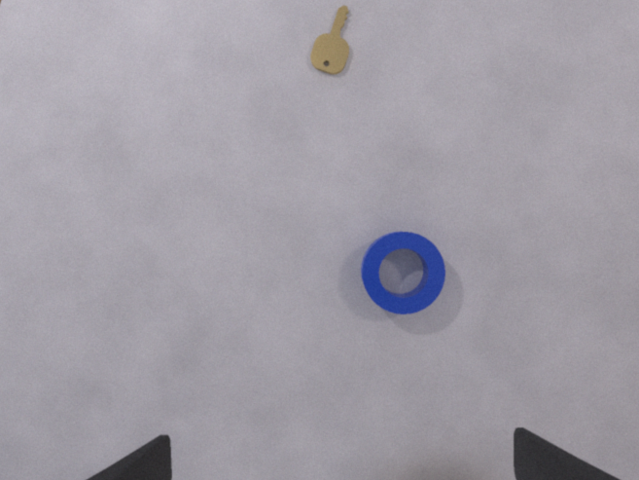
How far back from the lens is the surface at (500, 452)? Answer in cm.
31.5
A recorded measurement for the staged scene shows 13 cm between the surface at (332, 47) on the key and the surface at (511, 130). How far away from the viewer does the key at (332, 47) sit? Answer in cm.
30.2
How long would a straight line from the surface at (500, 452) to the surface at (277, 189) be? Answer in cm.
23.3
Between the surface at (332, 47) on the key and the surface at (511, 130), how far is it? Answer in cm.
13
